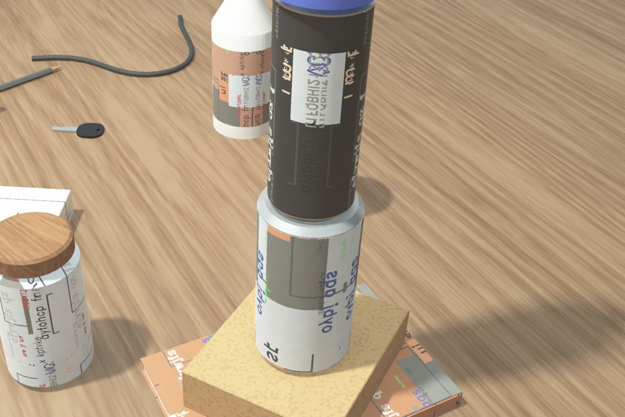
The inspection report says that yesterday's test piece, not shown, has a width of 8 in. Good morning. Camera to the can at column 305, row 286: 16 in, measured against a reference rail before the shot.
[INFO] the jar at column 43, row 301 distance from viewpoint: 17 in.
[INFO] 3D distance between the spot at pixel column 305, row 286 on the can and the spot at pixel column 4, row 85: 19 in.
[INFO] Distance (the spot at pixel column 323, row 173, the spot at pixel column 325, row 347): 4 in.
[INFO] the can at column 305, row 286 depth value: 16 in.
